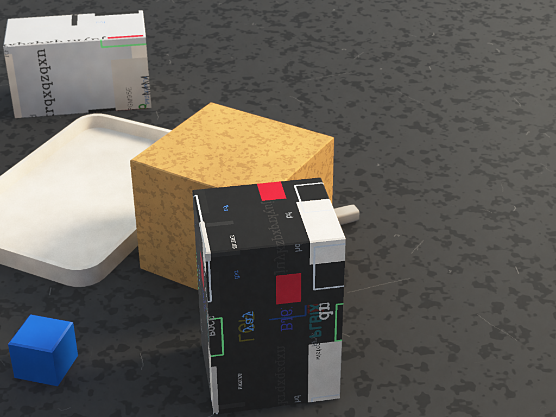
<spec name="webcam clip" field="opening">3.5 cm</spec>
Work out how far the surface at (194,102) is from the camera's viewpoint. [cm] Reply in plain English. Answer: The camera is 95.7 centimeters from the surface at (194,102).
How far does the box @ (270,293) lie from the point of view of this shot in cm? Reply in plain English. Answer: About 57.9 centimeters.
